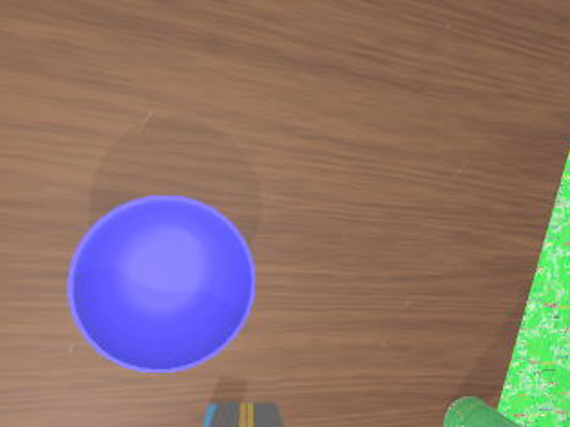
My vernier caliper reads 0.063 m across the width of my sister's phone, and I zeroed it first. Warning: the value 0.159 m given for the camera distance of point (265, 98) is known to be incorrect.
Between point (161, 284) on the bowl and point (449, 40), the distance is 0.317 m.
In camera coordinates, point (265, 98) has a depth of 0.316 m.
